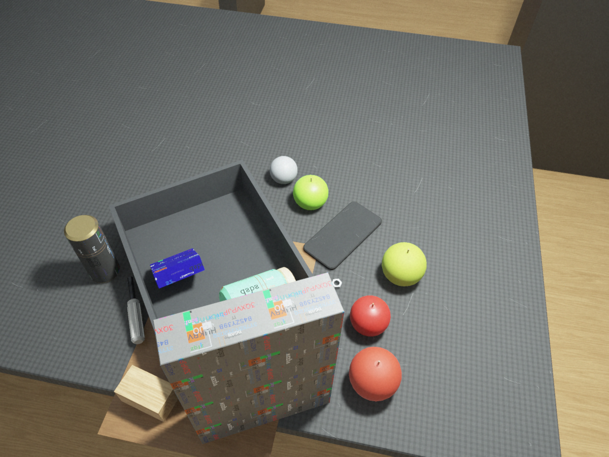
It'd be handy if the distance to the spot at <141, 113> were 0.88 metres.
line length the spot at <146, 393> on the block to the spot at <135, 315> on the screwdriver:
0.15 metres
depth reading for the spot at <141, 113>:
1.18 metres
